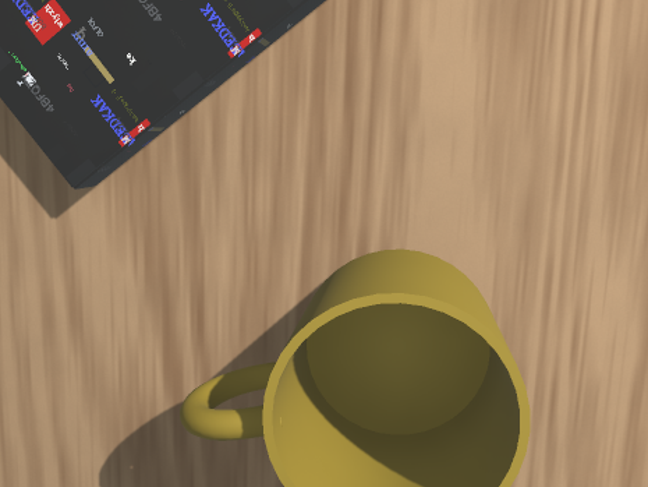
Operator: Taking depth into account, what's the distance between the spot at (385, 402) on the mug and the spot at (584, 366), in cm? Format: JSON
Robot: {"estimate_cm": 8.3}
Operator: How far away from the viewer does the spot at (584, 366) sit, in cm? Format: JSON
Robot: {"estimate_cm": 28.6}
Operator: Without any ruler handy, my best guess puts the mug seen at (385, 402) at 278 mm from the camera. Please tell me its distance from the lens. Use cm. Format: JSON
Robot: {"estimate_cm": 29.4}
